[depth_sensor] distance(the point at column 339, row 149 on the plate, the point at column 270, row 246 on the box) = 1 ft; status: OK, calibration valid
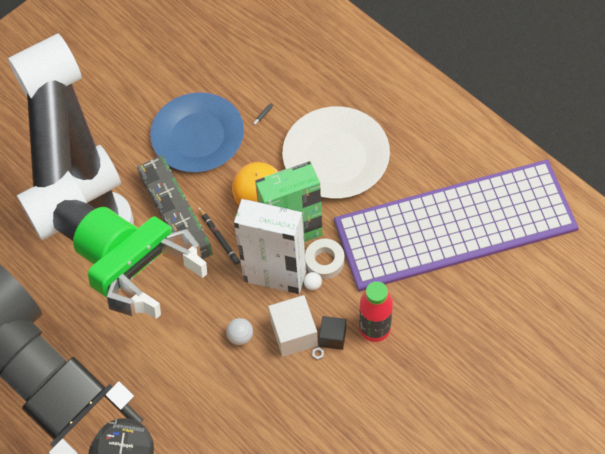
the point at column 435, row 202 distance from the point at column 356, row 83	1 ft
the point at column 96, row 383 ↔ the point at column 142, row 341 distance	1 ft
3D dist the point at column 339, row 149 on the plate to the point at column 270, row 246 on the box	1 ft
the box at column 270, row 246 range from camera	6 ft
